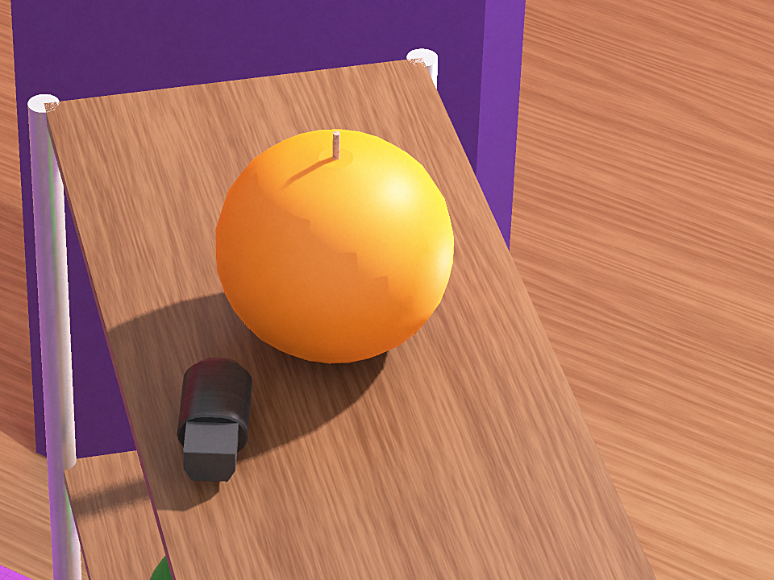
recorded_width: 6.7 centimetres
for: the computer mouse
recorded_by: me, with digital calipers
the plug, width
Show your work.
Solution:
Distance from the camera ≈ 104.8 cm
Edge pixels: (179, 416), (248, 422)
Size in pixels = sqrt((248 - 179)^2 + (422 - 416)^2) = 69 px
Focal length ≈ 3160 px
Real size = distance from the camera * size in pixels / focal length = 104.8 * 69 / 3160 = 2.3 cm
